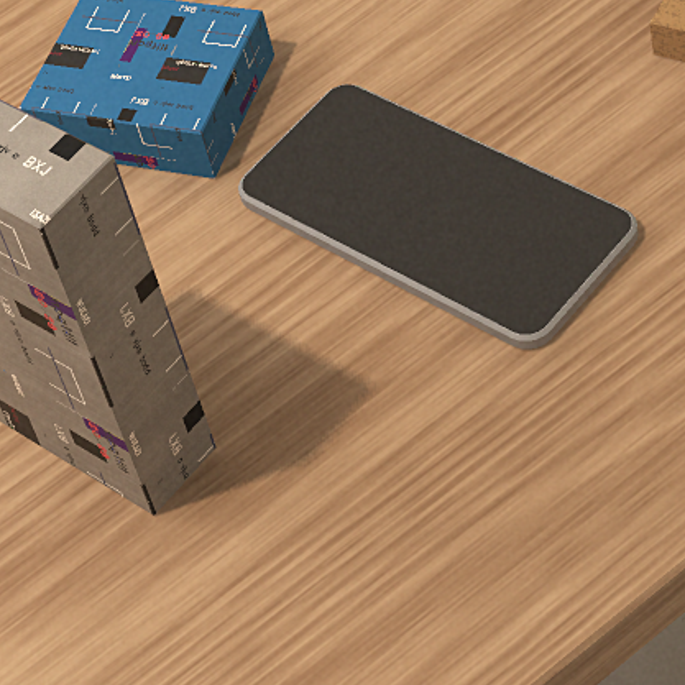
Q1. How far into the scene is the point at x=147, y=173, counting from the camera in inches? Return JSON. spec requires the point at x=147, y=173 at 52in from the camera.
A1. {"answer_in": 41}

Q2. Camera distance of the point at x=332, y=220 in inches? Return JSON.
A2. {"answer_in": 39}

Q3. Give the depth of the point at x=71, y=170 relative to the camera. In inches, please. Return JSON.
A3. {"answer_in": 32}

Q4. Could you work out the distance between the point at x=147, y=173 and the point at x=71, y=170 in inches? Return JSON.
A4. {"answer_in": 9}

